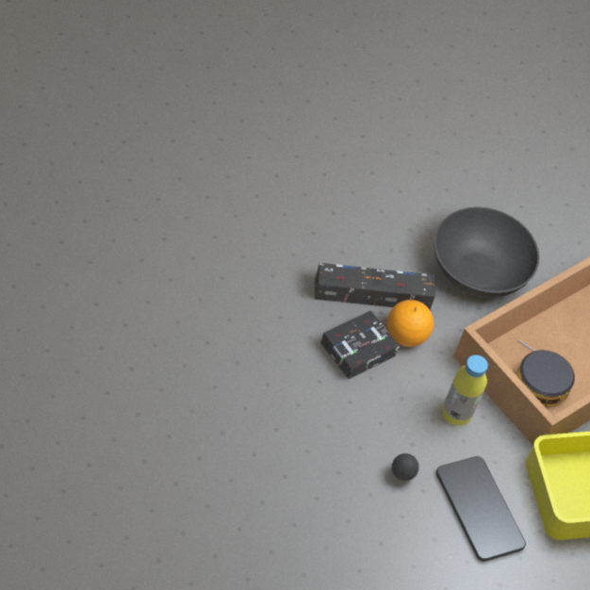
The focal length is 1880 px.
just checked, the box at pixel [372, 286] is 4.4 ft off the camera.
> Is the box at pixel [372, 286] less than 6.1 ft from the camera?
yep
